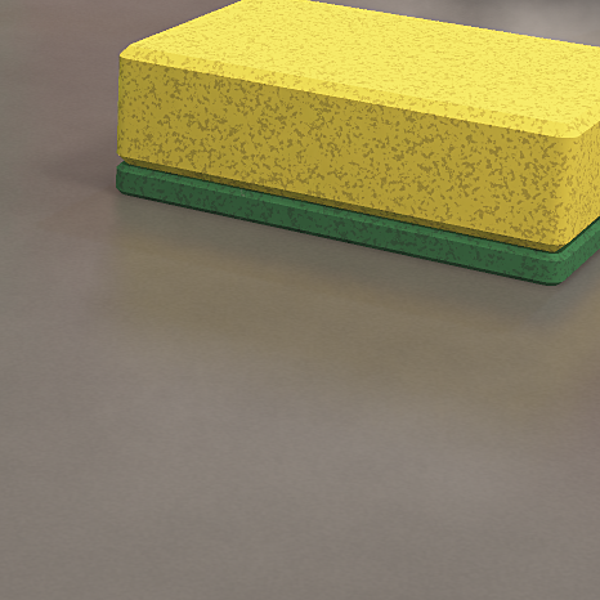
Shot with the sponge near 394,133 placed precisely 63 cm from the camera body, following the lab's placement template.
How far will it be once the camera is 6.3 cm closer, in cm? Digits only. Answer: 56.7
